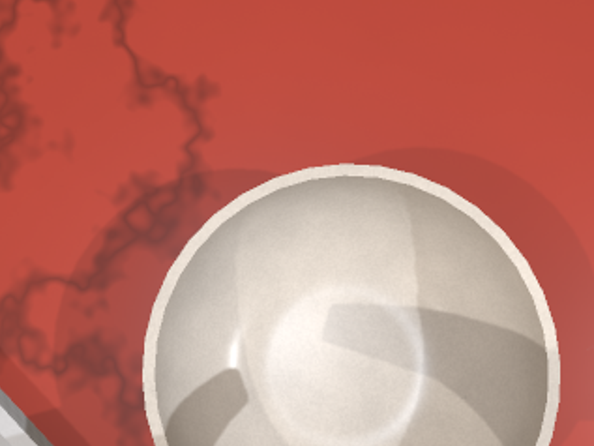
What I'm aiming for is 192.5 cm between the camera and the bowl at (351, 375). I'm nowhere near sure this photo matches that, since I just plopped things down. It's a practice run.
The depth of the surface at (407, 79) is 22.6 cm.
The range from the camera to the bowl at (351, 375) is 20.9 cm.
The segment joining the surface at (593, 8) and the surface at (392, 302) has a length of 11 cm.
